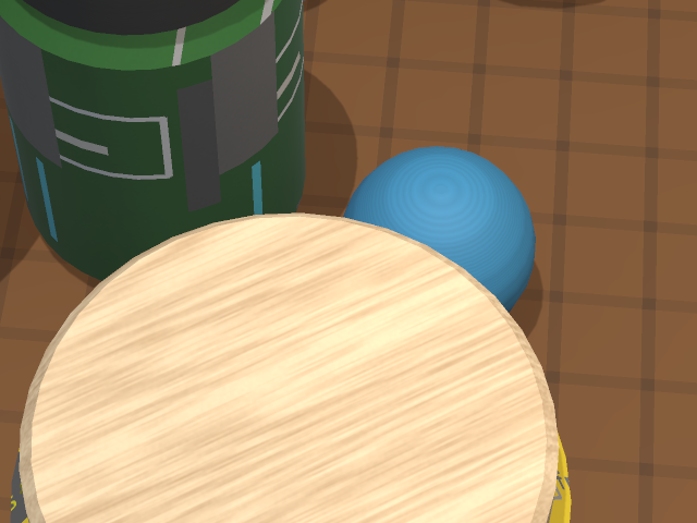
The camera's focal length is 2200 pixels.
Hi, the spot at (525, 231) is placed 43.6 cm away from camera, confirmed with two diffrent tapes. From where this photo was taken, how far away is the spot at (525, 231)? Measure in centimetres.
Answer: 43.6
